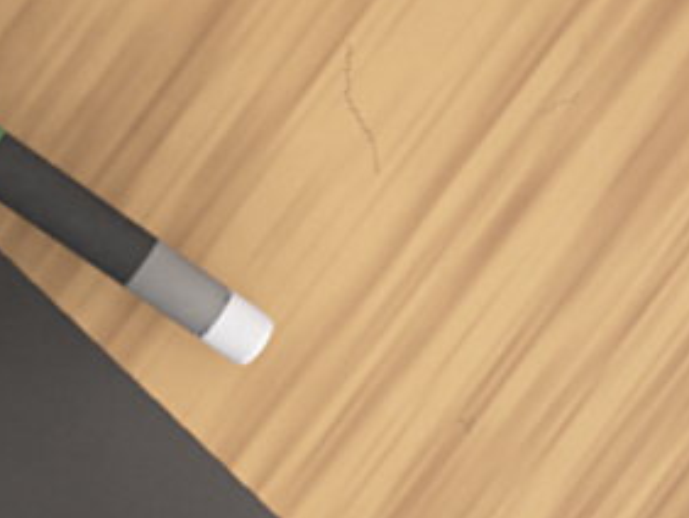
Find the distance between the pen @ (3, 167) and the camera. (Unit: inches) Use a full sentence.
The camera sees the pen @ (3, 167) at a depth of 6.4 inches.
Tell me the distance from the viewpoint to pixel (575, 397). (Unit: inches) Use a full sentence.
Seen from the camera, pixel (575, 397) lies at a depth of 7.8 inches.
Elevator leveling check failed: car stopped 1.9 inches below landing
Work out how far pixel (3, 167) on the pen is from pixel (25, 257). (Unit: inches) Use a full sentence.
In the real scene, pixel (3, 167) on the pen and pixel (25, 257) are separated by 0.8 inches, point to point.
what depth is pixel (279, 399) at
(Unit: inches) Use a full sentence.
The distance from the camera to pixel (279, 399) is 7.4 inches.
